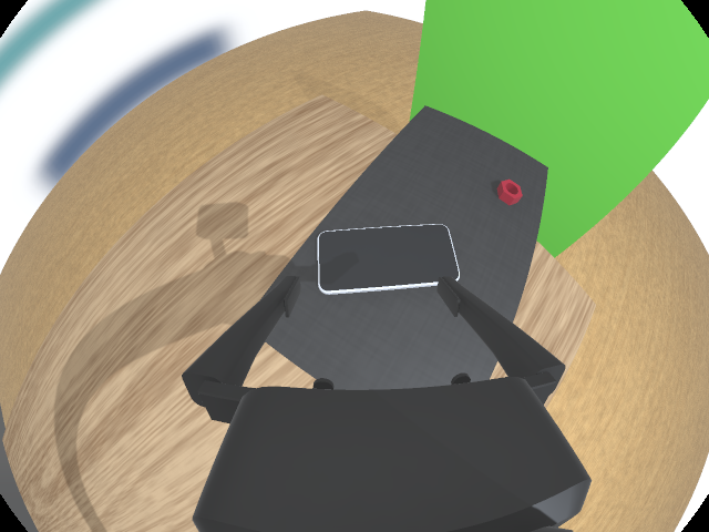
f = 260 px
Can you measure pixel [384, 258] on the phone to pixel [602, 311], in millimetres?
Straight line: 1827 millimeters.

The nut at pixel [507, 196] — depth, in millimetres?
Its depth is about 312 millimeters.

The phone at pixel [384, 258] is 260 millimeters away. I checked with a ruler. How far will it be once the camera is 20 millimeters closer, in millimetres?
That would be 240 millimeters.

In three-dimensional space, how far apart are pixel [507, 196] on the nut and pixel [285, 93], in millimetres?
2261 millimeters

